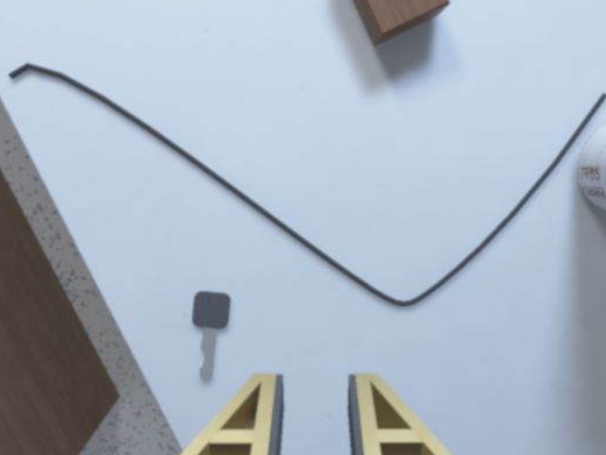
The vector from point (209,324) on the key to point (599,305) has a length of 24 cm.
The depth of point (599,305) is 31 cm.
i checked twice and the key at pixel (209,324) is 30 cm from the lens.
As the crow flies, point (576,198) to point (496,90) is 8 cm.
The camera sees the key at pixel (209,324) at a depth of 30 cm.
